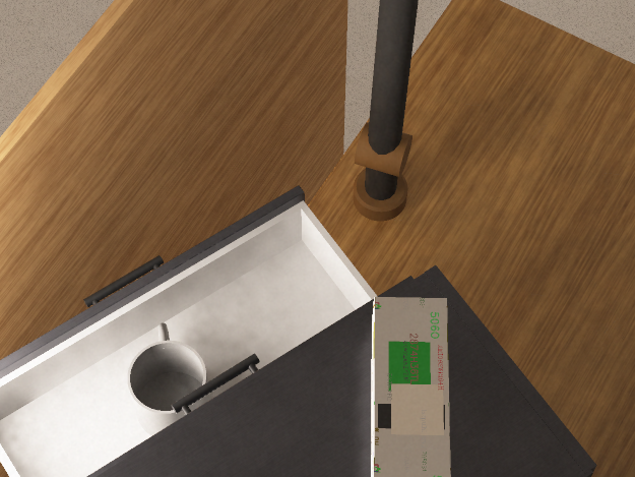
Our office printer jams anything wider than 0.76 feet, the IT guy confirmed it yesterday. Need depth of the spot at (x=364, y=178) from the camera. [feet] approx. 6.9 feet
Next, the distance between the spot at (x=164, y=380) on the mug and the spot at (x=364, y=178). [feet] approx. 1.7 feet
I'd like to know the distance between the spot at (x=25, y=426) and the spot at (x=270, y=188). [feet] approx. 3.4 feet
